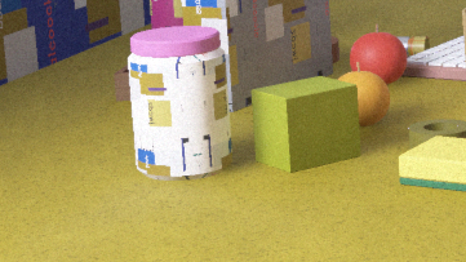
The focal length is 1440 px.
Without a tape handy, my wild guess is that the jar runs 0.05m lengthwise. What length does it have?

0.14m

